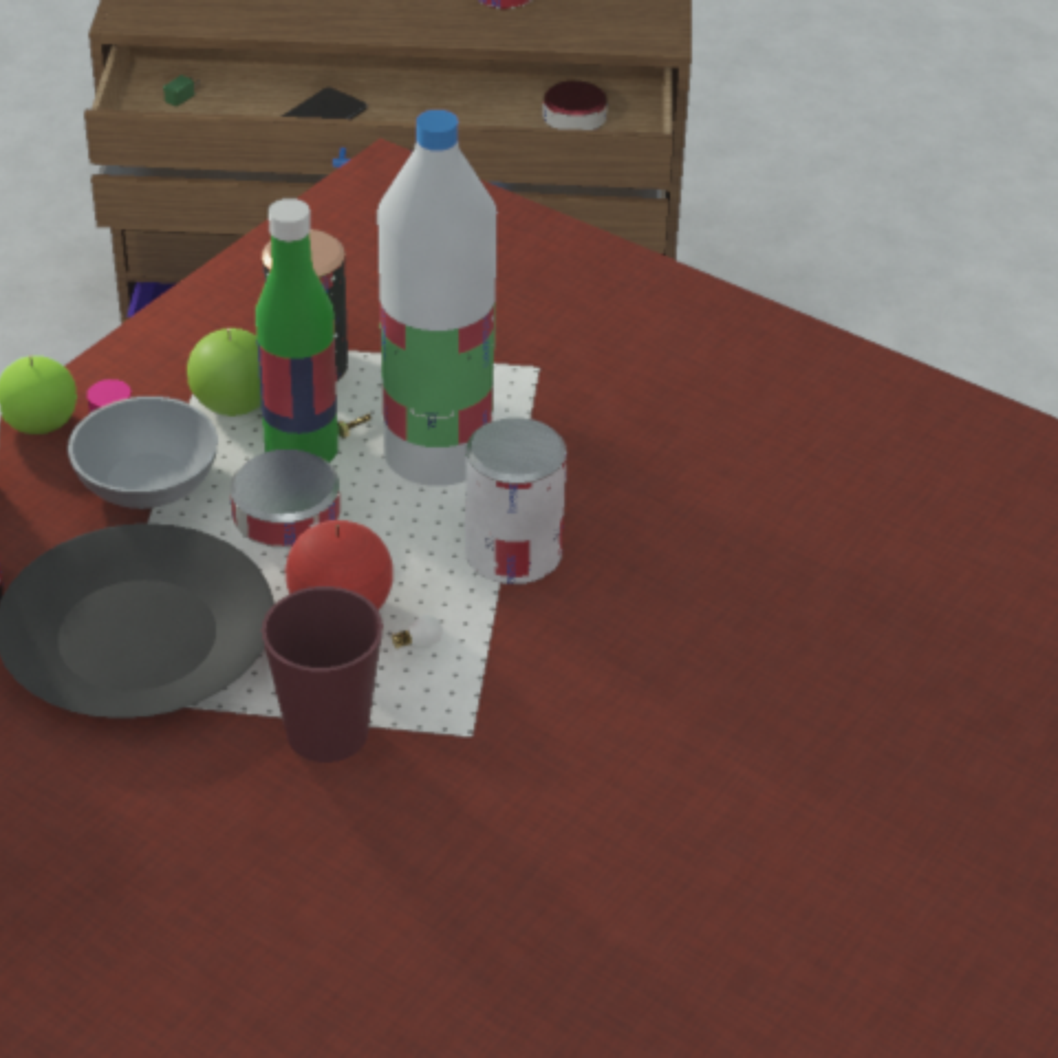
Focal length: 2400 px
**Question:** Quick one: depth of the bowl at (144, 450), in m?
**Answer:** about 1.93 m

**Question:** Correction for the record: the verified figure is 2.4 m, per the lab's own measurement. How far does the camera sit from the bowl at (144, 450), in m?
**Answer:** 2.4 m

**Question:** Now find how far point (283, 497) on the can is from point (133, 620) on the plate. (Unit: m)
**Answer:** about 0.19 m

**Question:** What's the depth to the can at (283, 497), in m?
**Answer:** about 2.29 m

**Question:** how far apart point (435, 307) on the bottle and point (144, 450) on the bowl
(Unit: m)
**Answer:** about 0.36 m

